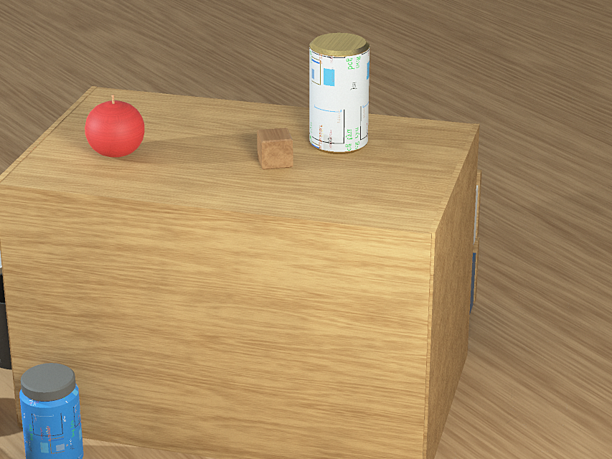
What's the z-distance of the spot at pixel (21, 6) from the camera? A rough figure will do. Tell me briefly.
Along the camera's viewing axis, the spot at pixel (21, 6) is 3.2 m out.

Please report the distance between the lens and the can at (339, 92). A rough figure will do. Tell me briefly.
The distance from the camera to the can at (339, 92) is 1.7 m.

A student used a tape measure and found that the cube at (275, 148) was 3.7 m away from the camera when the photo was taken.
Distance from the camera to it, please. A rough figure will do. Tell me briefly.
The z-distance from the camera to the cube at (275, 148) is 3.7 m.

